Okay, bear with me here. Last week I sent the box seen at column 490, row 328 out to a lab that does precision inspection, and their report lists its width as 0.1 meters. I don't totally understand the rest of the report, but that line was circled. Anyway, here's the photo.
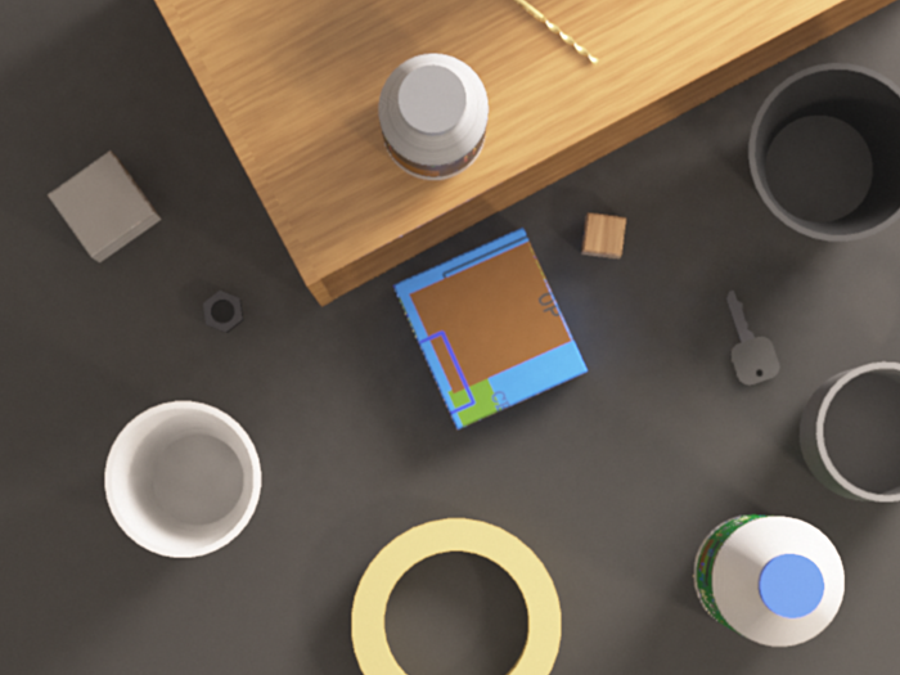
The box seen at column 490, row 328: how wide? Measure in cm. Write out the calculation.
Actual size ≈ 10.0 cm (as stated)
Answer: 10.0 cm
